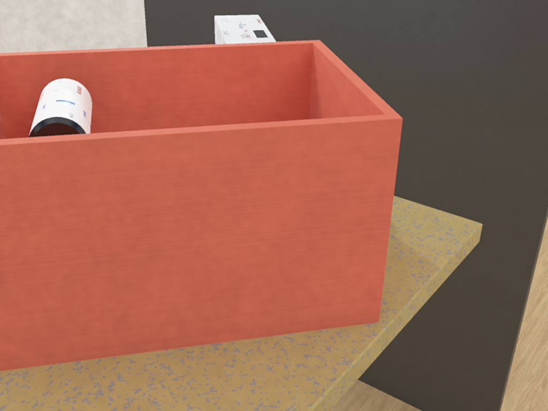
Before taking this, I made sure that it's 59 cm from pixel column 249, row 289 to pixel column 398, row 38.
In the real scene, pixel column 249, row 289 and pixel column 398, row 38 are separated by 59 cm, point to point.
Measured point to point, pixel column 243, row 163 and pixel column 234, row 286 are 10 cm apart.
